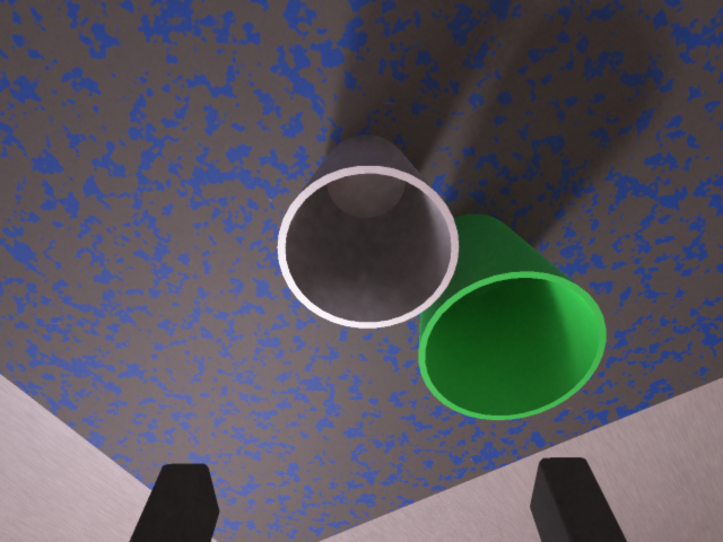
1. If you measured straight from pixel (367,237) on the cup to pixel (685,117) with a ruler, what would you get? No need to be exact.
19 centimeters
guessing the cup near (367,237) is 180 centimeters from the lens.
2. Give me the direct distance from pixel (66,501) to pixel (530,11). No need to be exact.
178 centimeters
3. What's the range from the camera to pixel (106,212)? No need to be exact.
29 centimeters
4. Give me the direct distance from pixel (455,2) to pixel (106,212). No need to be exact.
23 centimeters
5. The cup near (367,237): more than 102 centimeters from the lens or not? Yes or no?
no
